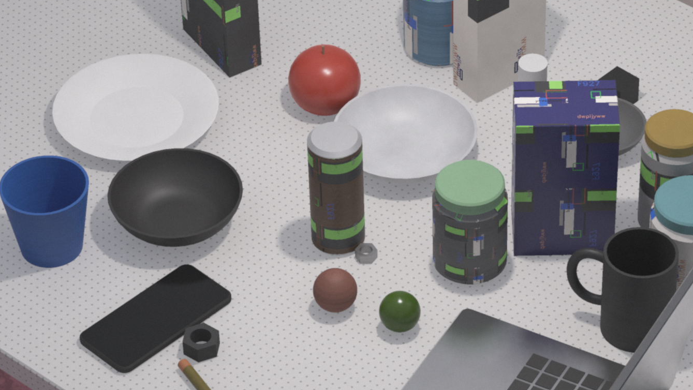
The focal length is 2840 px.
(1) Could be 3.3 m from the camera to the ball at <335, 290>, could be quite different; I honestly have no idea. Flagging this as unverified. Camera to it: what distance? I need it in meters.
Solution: It's 2.7 m away.
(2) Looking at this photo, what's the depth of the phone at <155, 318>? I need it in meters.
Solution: I'd say 2.72 m.
